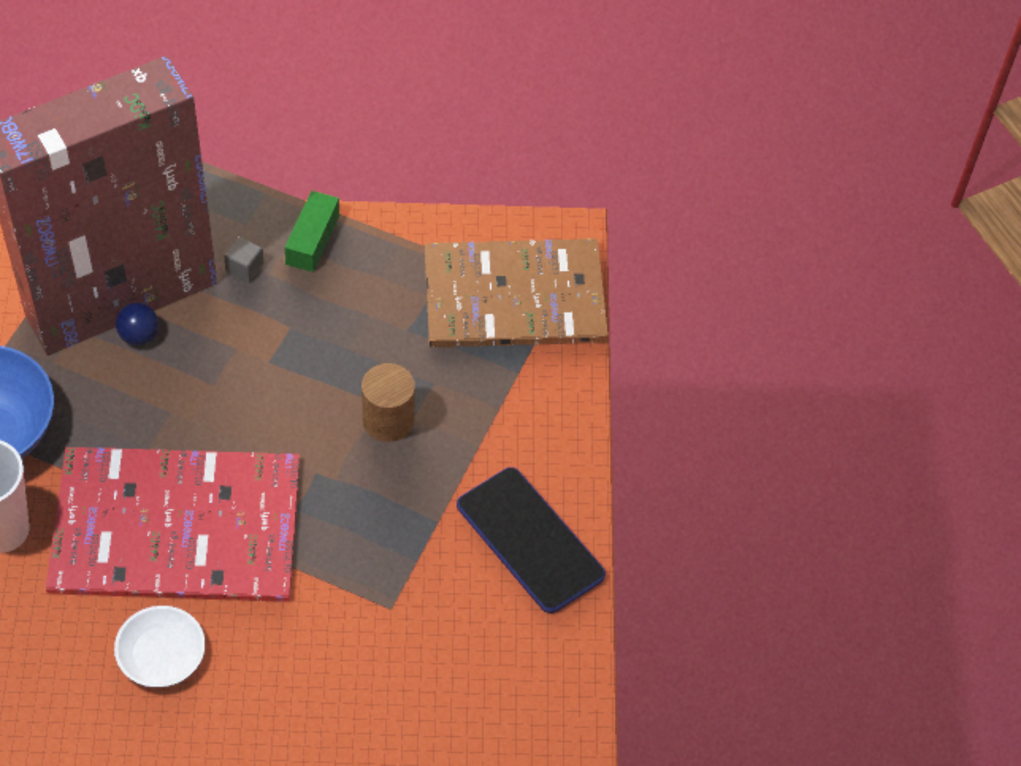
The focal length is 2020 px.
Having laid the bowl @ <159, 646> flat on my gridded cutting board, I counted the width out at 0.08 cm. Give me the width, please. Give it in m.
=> 0.08 cm can't be right. It looks like about 0.08 metres.
